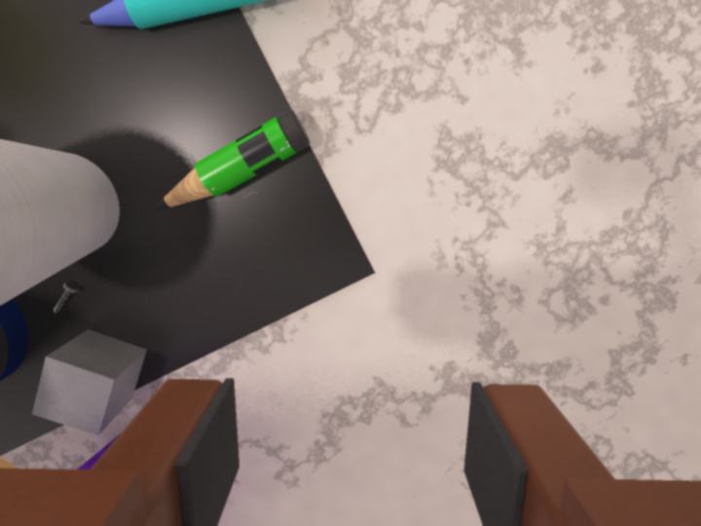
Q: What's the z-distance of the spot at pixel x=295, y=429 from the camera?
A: approximately 0.255 m
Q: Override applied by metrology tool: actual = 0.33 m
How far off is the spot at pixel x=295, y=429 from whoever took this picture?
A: 0.33 m
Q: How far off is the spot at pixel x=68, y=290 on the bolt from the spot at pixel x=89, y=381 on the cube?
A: approximately 0.067 m
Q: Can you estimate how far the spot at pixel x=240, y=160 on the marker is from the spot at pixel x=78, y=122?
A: approximately 0.116 m
